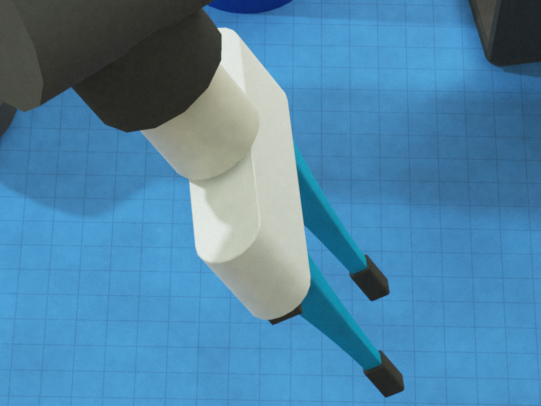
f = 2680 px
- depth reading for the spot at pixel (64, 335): 60 in
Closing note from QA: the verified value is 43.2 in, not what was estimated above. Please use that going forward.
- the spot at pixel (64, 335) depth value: 43.2 in
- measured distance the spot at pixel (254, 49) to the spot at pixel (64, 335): 6.8 in
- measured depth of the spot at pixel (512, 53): 46.5 in
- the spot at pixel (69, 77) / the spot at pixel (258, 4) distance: 17.5 in
